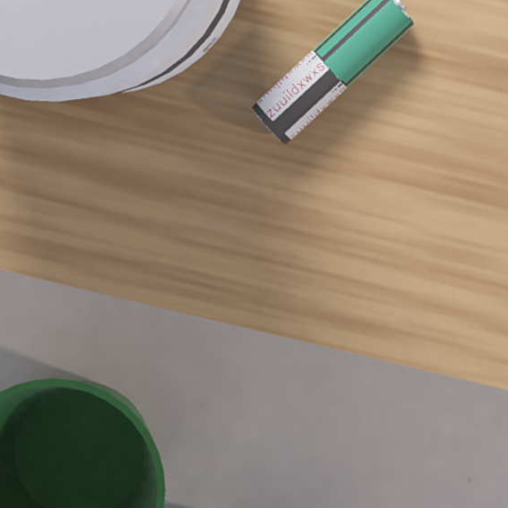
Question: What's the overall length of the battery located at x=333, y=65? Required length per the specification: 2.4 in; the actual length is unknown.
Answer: about 2 in

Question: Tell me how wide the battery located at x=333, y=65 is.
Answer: about 0.6 in

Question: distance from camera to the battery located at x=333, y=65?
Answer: about 25 in

